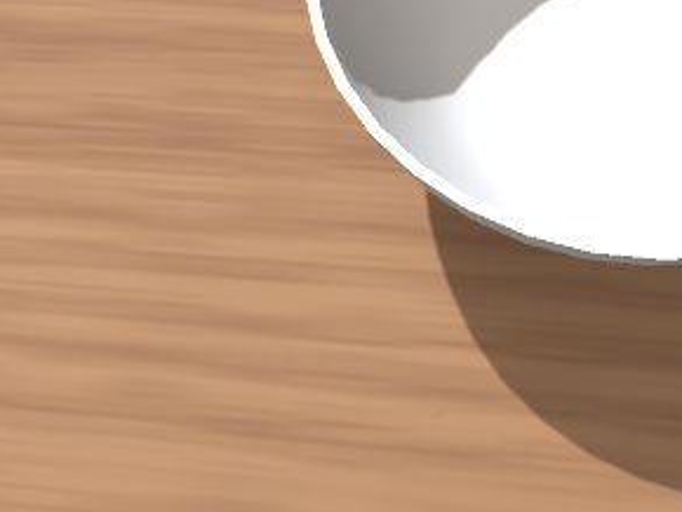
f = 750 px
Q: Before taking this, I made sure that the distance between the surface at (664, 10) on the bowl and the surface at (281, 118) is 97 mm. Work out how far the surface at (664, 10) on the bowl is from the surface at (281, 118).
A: 97 mm
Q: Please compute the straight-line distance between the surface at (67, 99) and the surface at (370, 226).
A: 87 mm
